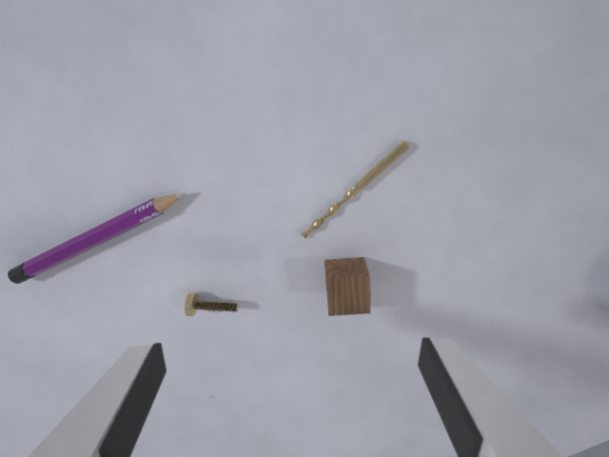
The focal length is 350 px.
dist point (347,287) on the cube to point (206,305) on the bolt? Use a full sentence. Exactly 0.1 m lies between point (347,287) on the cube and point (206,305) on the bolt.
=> Between point (347,287) on the cube and point (206,305) on the bolt, the distance is 0.1 m.
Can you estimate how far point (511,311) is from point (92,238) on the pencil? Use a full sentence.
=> As the crow flies, point (92,238) on the pencil to point (511,311) is 0.292 m.
